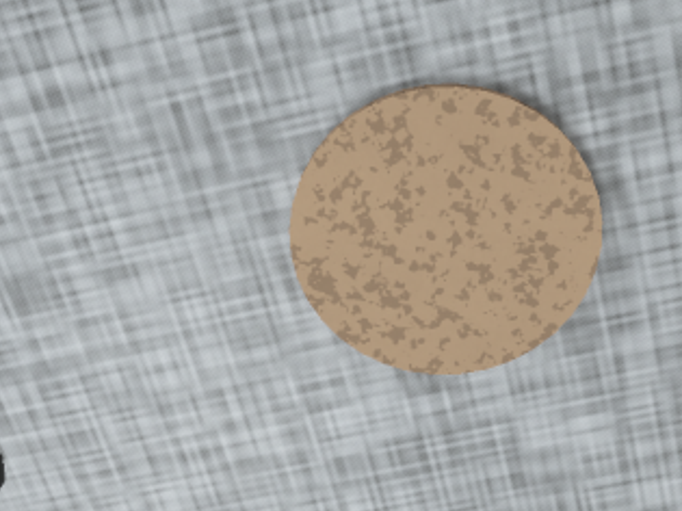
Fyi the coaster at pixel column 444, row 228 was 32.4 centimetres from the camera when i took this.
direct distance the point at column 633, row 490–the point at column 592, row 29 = 18.2 centimetres.
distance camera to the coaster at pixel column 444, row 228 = 32.4 centimetres.
